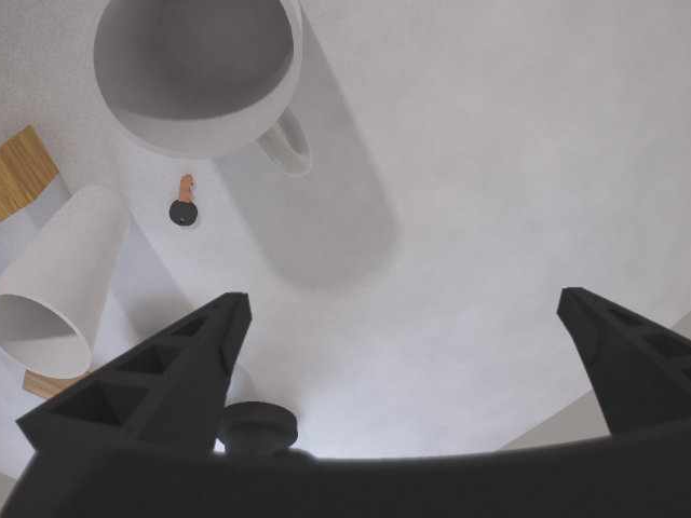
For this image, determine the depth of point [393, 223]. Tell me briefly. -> Point [393, 223] sits 28.7 centimetres from the camera.
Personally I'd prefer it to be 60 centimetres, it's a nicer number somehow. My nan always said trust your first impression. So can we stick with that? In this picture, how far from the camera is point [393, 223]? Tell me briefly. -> Relative to the camera, point [393, 223] sits at a depth of 28.7 centimetres.
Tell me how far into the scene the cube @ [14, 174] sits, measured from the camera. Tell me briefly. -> The camera is separated from the cube @ [14, 174] by 18.8 centimetres.
